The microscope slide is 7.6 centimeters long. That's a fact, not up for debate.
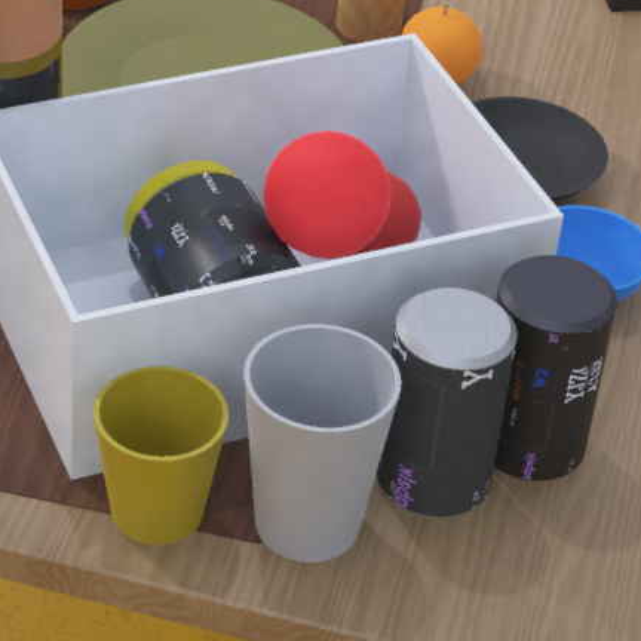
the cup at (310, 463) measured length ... 12.9 centimeters
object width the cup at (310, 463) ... 7.4 centimeters
